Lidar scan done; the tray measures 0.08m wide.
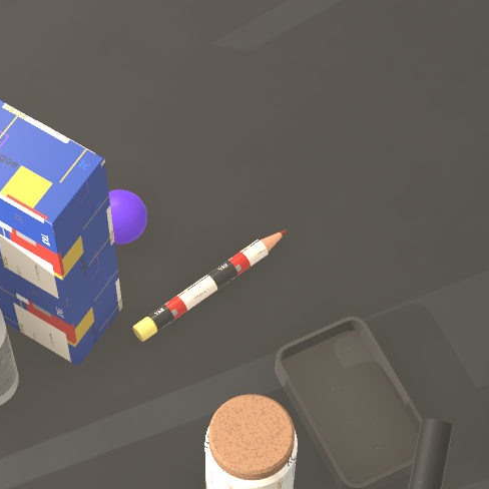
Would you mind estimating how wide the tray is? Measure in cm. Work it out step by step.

Physical size = 8.0 cm, as given
No estimate is needed, so the answer is 8.0 cm.
